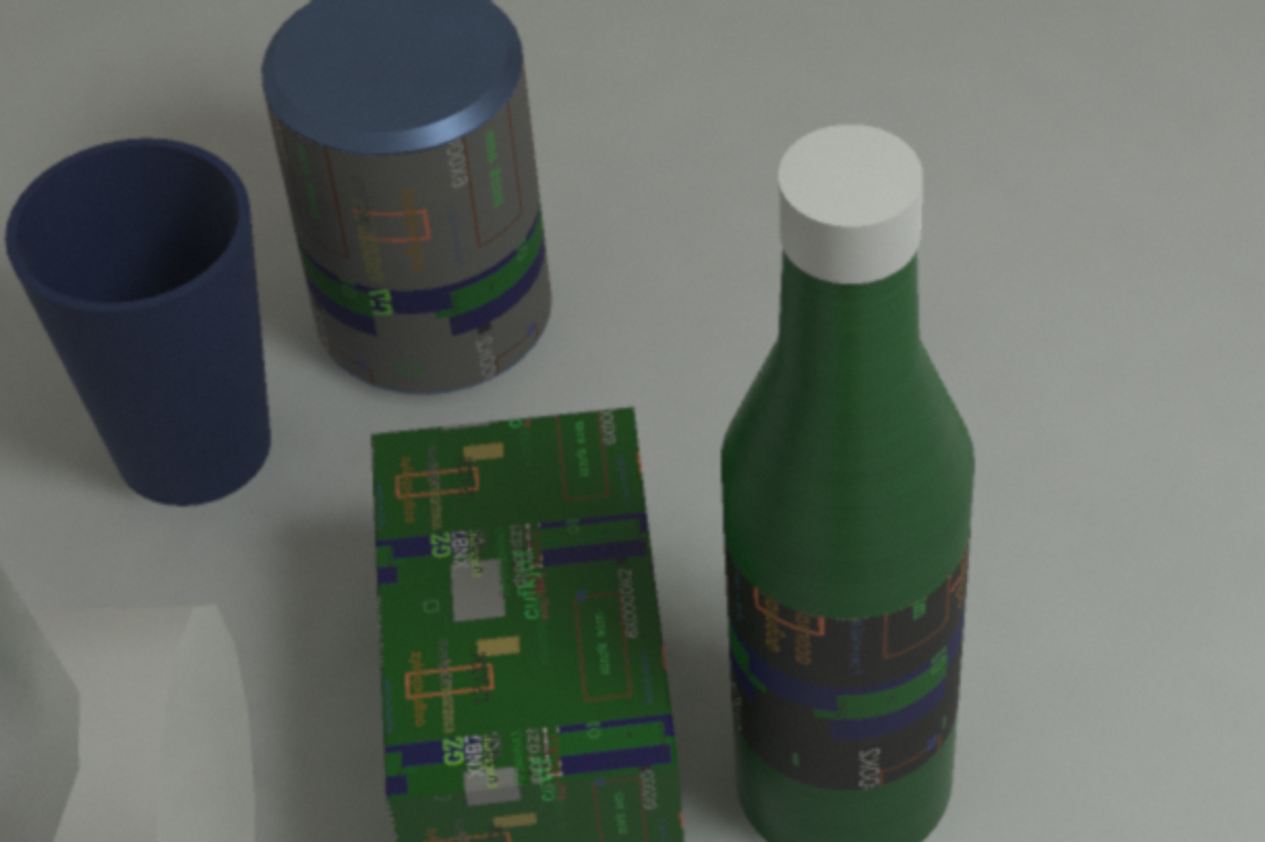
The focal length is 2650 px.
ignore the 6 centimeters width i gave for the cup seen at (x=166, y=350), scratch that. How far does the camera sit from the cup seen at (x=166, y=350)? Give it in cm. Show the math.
True span ~ 5.9 cm
Endpoints: (65, 367), (256, 272)
Apparent span = sqrt((256 - 65)**2 + (367 - 272)**2) = 213 px
Depth = focal length * true span / apparent span = 2650 * 5.9 / 213 = 73.4 cm
